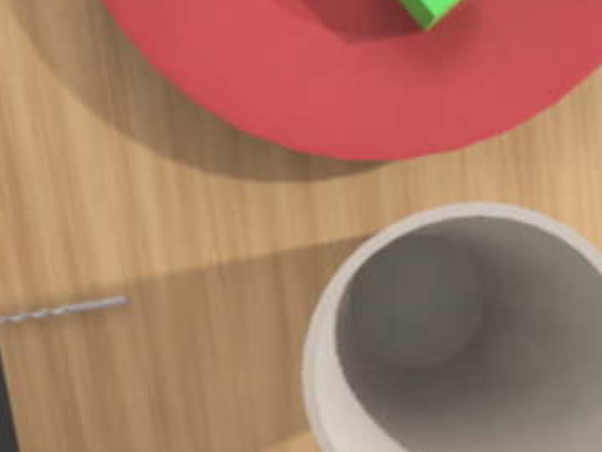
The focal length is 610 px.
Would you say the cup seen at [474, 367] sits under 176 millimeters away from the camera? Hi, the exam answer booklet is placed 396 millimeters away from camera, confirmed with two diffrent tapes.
nope
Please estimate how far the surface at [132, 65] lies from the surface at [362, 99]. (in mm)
85 millimeters
